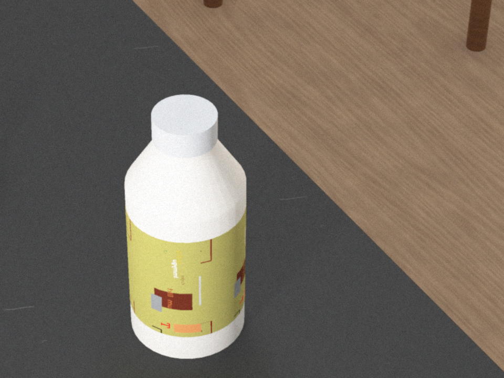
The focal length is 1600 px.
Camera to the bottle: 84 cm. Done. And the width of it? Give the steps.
Distance ≈ 84.0 cm, as given
Opposite edges: (126, 226), (245, 226)
Span in the image = 245 - 126 = 119 px
True span = distance × span in the image / focal length = 84.0 × 119 / 1600 = 6.2 cm
